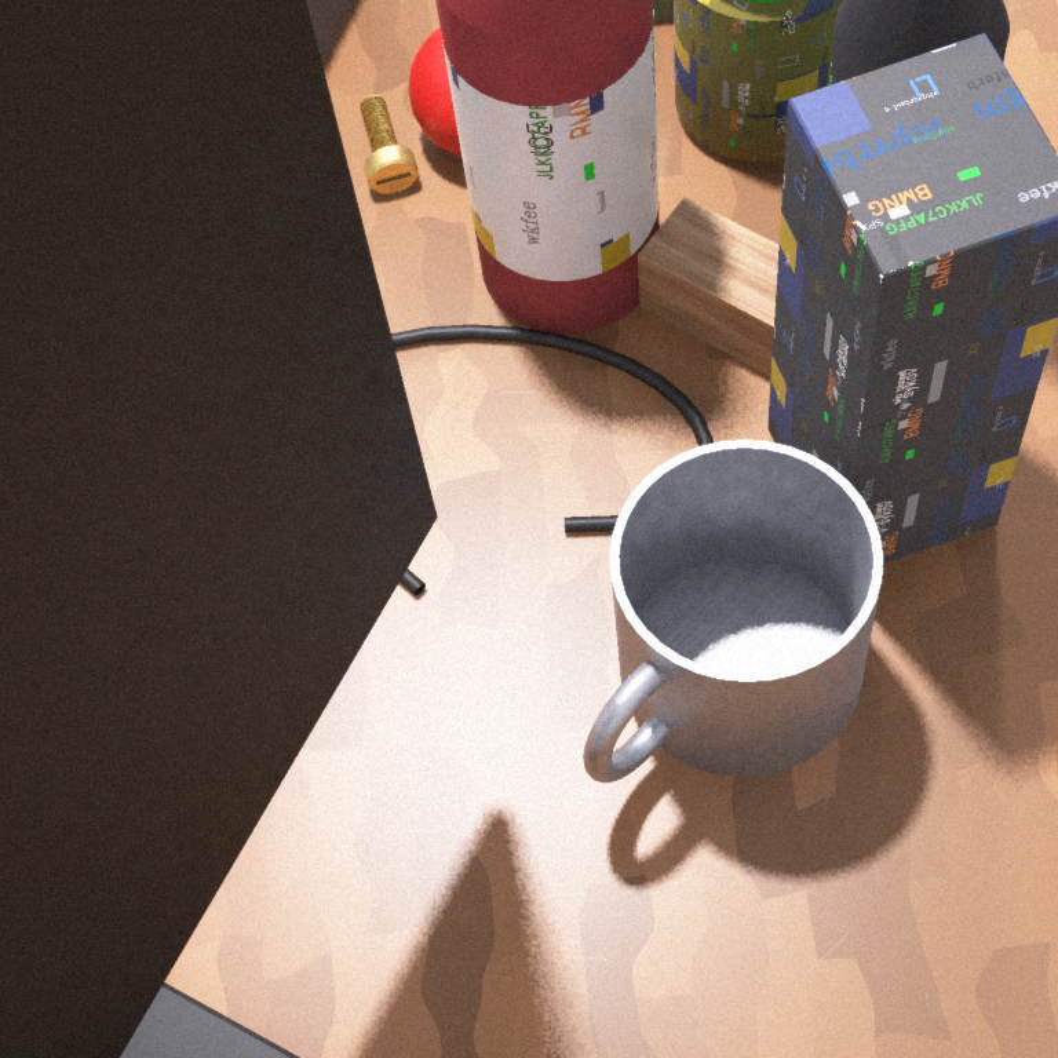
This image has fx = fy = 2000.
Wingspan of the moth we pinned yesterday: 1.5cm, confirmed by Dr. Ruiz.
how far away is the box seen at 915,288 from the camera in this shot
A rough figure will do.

59cm or so.

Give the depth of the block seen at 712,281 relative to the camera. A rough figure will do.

Roughly 79cm from the viewpoint.

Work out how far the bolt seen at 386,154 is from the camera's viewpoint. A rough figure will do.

About 86cm.

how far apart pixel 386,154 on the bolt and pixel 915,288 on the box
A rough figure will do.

It's about 32cm.

